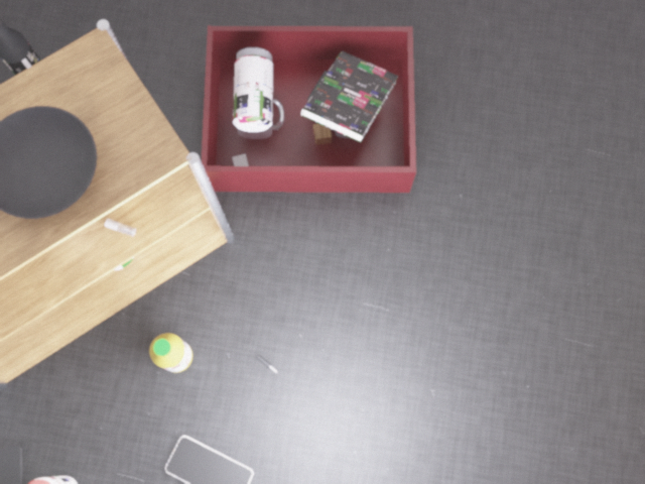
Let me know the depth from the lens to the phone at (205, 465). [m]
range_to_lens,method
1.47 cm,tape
It looks closer to 1.47 m, so I'd double-check that 1.47 cm.
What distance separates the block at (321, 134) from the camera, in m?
Close to 1.6 m.
